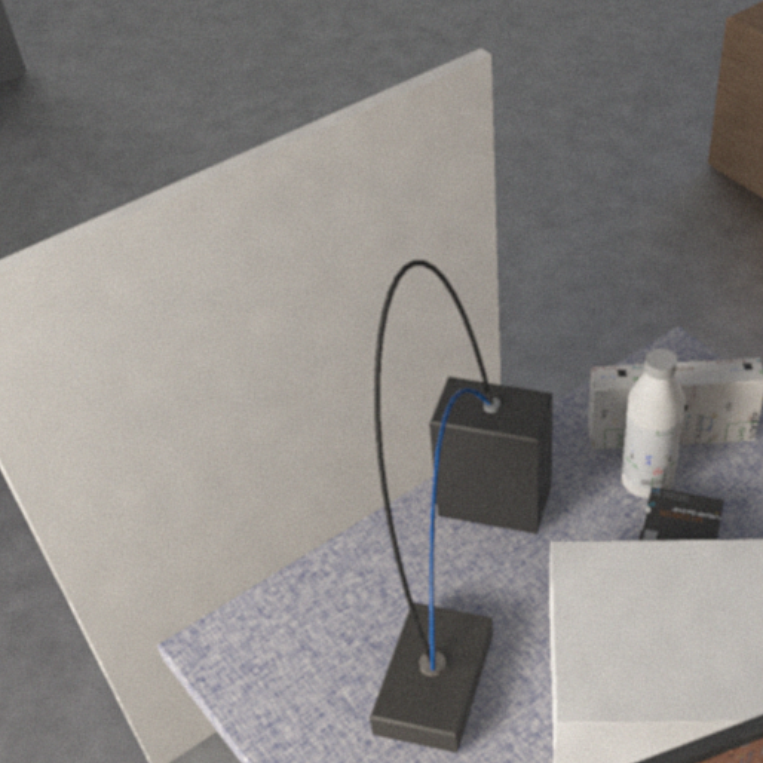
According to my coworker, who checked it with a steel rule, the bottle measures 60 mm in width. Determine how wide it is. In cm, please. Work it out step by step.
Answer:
Actual size ≈ 6.0 cm (as stated)
There's nothing to calculate: the width is 6.0 cm.
